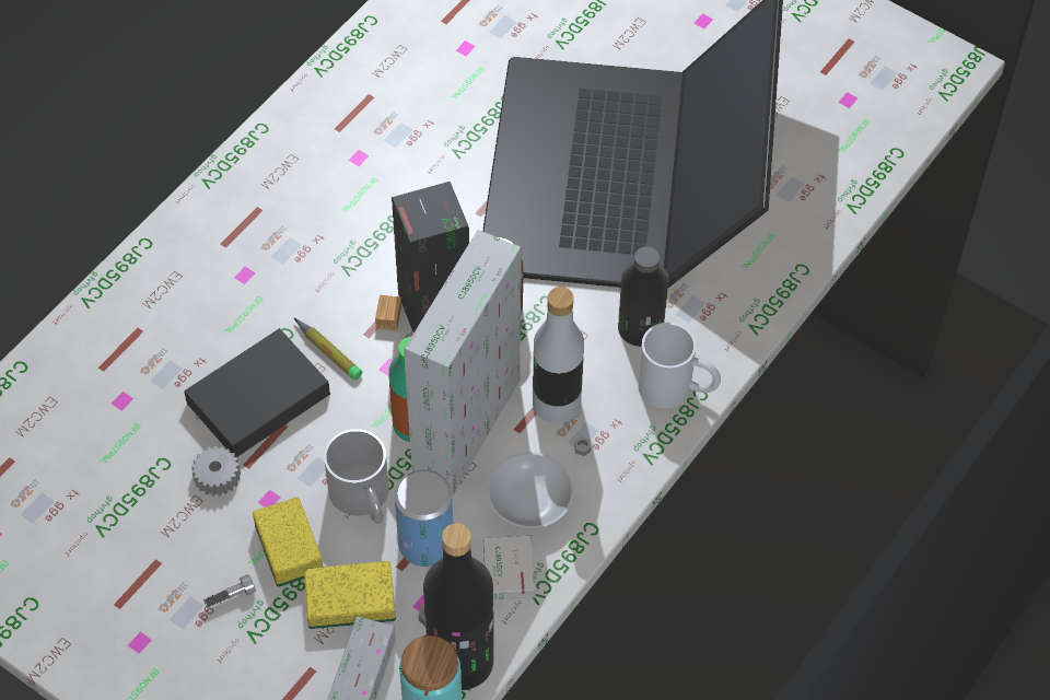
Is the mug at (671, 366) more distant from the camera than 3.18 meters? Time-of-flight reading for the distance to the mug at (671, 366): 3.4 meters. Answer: Yes.
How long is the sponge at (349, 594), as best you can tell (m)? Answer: Around 0.12 meters.
